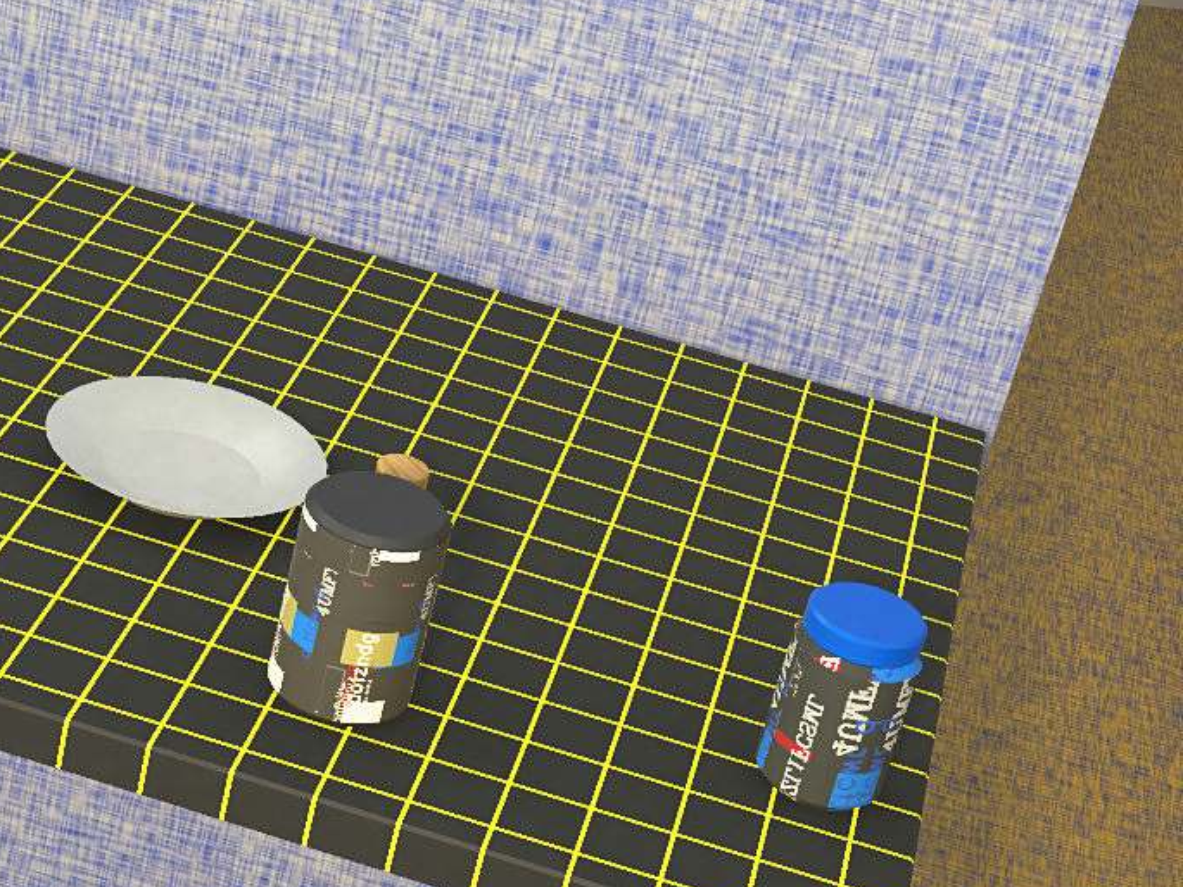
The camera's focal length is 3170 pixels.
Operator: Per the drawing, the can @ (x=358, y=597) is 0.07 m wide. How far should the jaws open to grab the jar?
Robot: 0.06 m
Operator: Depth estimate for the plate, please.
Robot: 1.74 m
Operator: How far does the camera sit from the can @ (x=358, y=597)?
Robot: 1.49 m
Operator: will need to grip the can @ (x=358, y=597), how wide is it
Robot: 0.07 m
